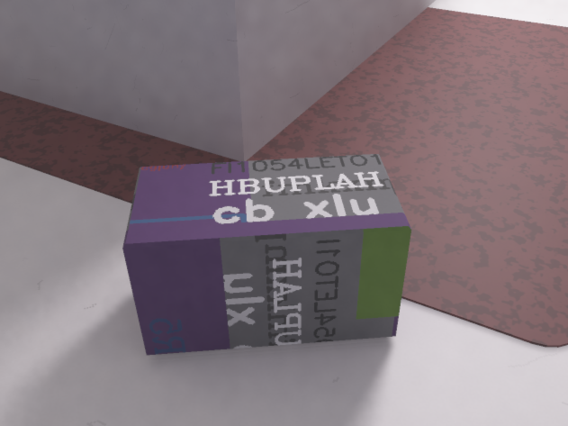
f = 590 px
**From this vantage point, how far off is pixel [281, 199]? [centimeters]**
17.4 cm

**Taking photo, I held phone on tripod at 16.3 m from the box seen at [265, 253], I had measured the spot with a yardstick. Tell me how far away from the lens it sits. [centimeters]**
Roughly 16.3 cm. The 16.3 m figure must have the wrong number or unit.

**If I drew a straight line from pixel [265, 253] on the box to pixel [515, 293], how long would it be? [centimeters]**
9.7 cm

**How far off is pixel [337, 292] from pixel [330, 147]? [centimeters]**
12.8 cm

